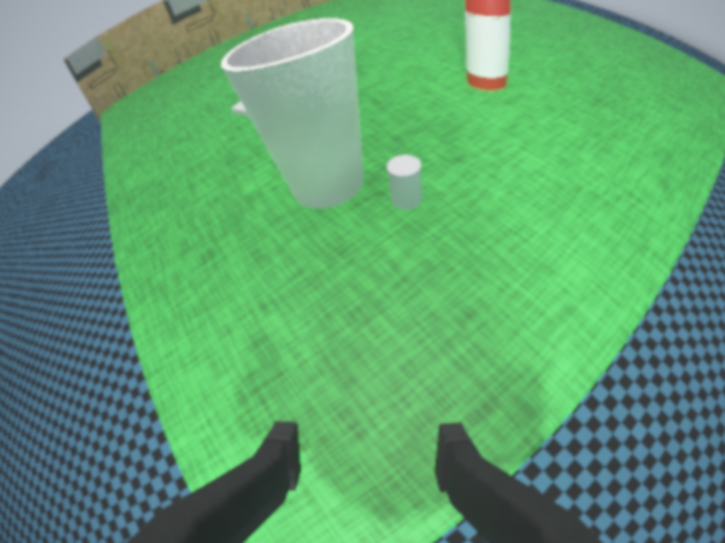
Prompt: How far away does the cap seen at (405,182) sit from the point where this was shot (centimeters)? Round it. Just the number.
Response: 22

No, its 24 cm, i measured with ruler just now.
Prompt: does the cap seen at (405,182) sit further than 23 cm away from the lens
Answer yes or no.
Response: Yes

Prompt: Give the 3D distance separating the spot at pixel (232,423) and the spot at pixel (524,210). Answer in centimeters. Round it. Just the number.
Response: 24

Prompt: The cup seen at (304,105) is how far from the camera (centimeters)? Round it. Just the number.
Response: 20

